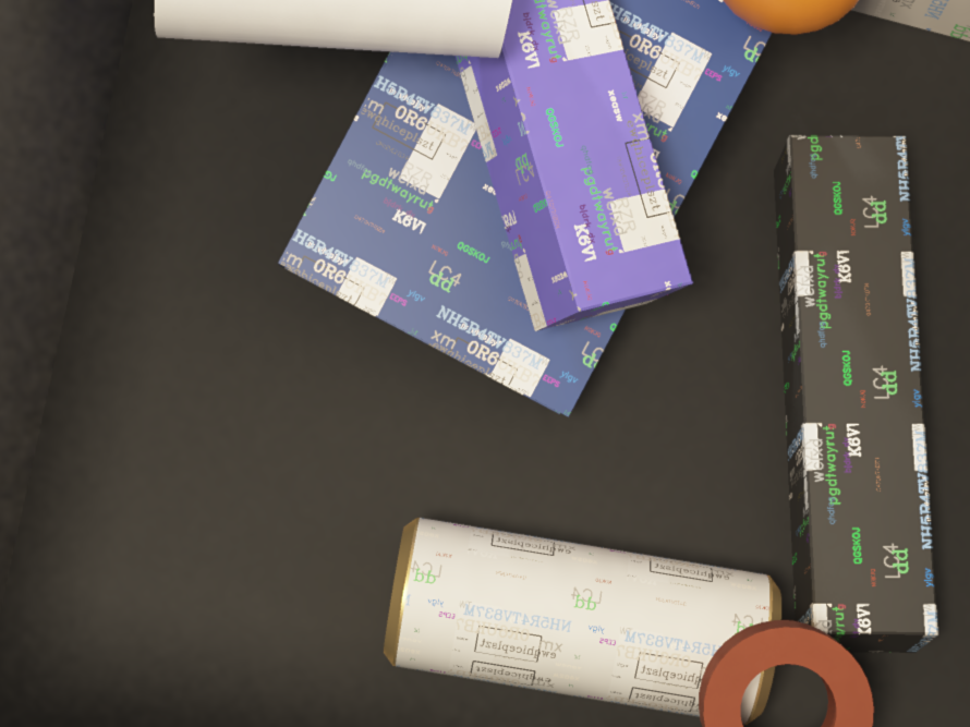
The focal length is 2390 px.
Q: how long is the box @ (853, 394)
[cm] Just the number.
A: 19.1
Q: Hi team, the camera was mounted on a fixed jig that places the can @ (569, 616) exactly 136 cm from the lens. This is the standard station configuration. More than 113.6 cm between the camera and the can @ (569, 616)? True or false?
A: true
